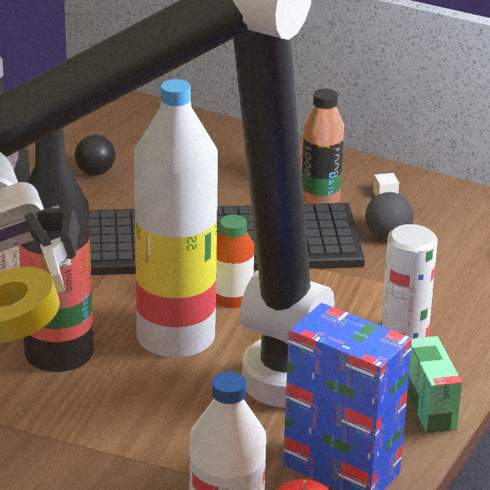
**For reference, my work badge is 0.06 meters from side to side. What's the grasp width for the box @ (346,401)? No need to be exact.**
0.1 meters

